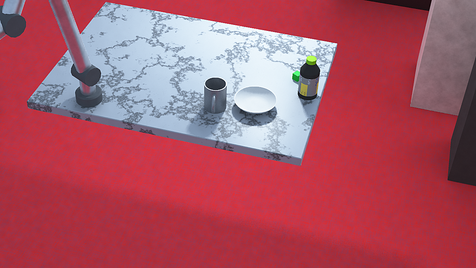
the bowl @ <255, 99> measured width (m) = 0.13
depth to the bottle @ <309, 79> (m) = 2.21
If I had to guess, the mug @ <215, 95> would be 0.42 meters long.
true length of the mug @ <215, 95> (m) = 0.11
